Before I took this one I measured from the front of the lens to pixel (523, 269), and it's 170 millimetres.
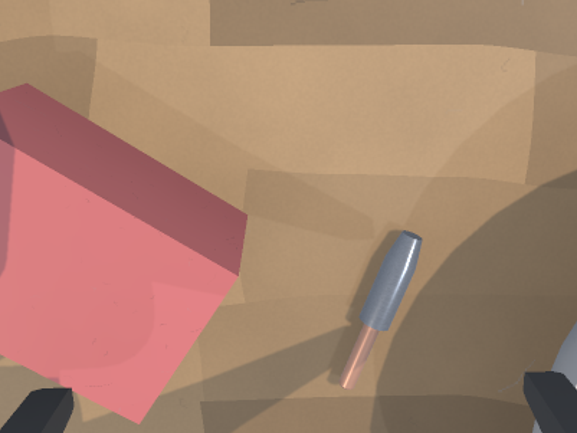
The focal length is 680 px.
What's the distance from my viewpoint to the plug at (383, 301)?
164 millimetres
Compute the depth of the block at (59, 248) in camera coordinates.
127 millimetres
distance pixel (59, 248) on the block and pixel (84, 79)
46 millimetres
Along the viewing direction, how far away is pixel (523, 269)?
170 millimetres
